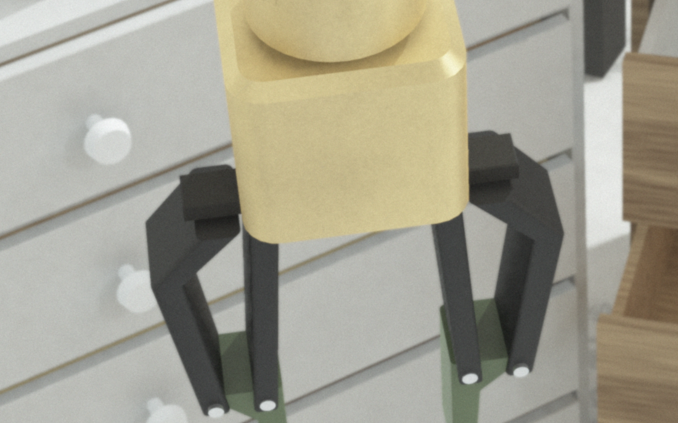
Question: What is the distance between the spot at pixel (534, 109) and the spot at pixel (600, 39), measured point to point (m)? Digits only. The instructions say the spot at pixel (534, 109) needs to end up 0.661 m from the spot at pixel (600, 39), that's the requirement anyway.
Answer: 0.672

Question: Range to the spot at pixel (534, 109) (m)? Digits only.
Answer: 1.44

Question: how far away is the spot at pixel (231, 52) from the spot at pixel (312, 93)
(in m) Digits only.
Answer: 0.024

